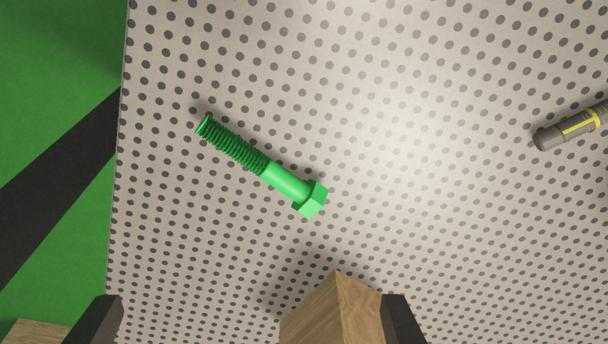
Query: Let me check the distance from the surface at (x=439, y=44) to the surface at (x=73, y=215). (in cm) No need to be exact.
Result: 142cm
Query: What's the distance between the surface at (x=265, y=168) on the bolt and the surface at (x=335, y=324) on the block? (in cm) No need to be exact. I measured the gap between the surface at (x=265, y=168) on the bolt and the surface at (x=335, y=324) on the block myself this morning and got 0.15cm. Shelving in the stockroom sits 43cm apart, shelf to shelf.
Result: I think there's been a mix-up: it looks like 10cm, not 0.15cm.
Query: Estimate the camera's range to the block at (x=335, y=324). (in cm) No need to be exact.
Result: 22cm
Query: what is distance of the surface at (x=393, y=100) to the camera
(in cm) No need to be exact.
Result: 19cm
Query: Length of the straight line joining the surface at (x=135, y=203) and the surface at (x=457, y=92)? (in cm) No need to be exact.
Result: 18cm
